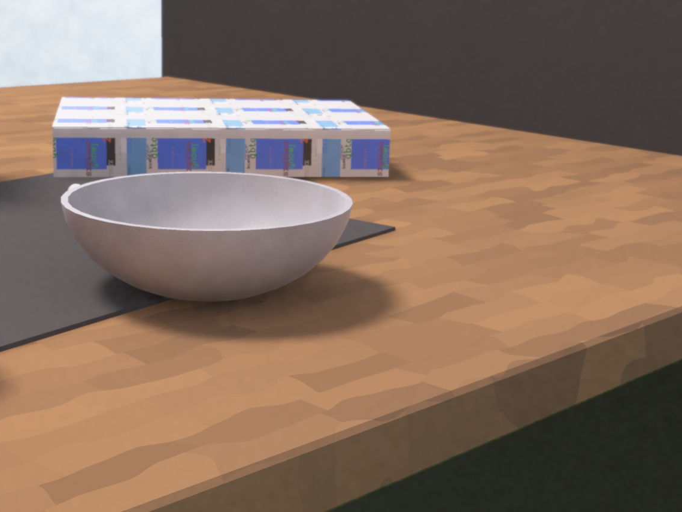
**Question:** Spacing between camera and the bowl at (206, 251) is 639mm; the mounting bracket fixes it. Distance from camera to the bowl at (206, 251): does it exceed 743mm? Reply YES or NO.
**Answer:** NO

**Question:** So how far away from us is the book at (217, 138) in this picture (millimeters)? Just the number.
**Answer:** 1055

